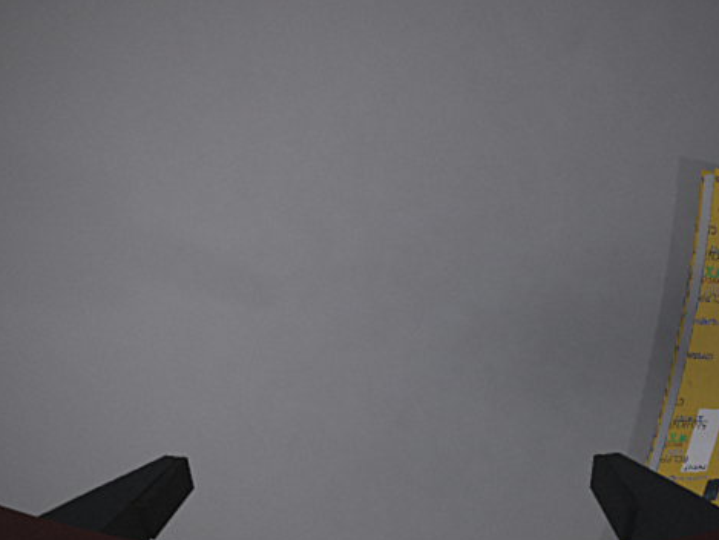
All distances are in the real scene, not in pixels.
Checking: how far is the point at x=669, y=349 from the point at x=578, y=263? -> Approx. 6 cm
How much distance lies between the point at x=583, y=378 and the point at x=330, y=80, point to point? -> Approx. 16.4 cm
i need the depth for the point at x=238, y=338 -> Approx. 21.5 cm
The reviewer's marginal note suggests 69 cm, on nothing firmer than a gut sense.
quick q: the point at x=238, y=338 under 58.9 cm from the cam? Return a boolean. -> True
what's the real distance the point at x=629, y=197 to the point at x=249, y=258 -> Approx. 16.1 cm
